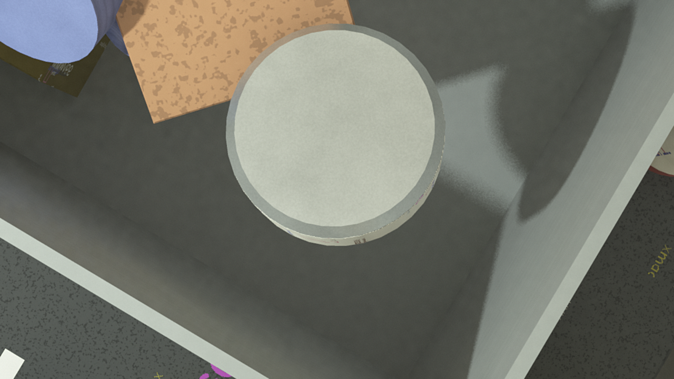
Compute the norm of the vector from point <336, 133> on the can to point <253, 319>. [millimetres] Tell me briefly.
Estimated: 122 millimeters.
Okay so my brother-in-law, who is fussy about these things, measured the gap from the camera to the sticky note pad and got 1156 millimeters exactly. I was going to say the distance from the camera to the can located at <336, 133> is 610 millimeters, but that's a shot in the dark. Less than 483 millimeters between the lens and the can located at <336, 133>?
yes
